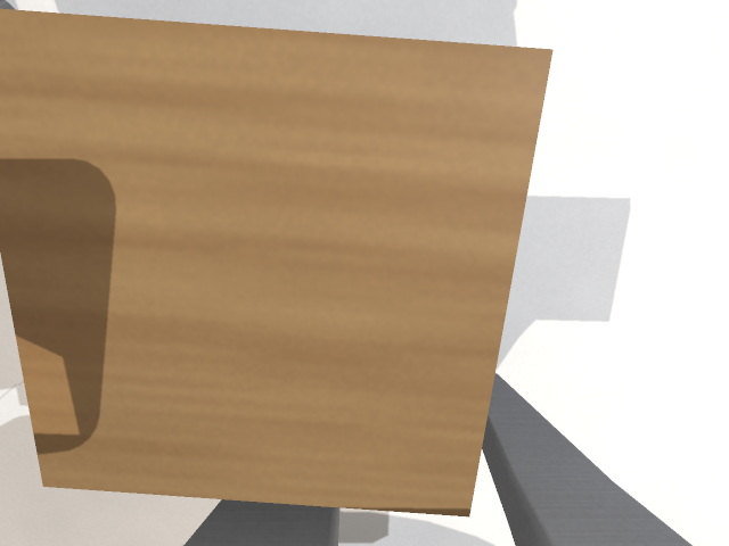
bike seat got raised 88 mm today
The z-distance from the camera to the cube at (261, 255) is 44 mm.
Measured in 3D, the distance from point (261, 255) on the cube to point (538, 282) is 69 mm.
